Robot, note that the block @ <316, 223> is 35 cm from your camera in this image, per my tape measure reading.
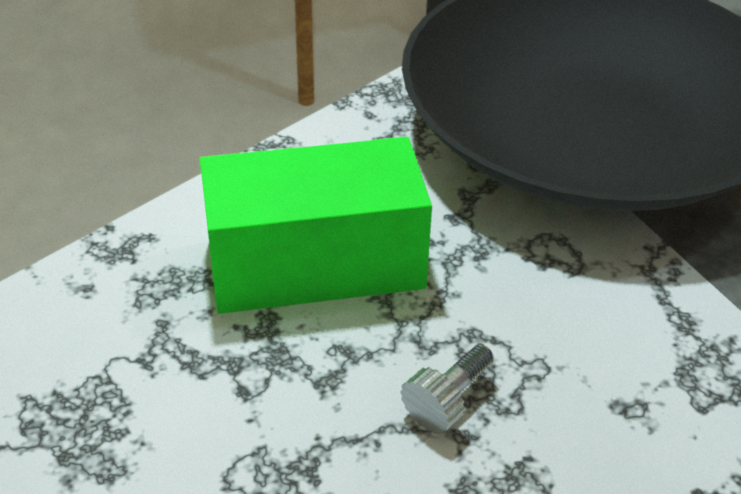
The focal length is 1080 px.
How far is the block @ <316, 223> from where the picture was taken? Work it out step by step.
Distance from the camera = 35.0 cm, as given
Answer: 35.0 cm
